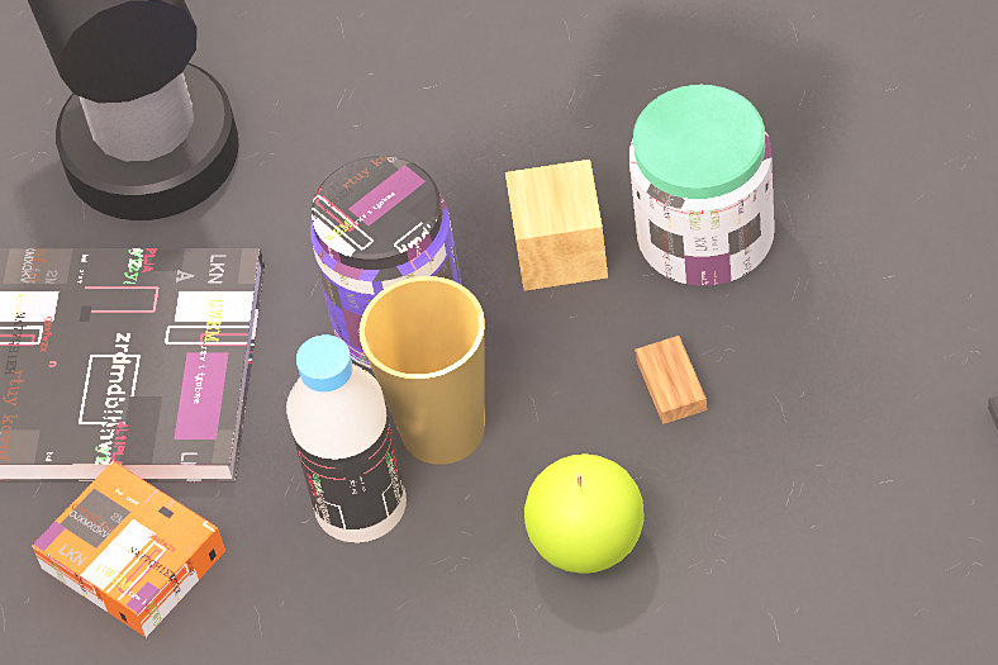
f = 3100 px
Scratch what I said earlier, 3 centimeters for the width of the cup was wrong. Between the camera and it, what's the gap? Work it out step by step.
Actual span ≈ 6.6 cm
Endpoints: (372, 370), (484, 370)
Span in the image = 484 - 372 = 112 px
Distance from the camera = focal length * actual span / span in the image = 3100 * 6.6 / 112 = 182.7 cm
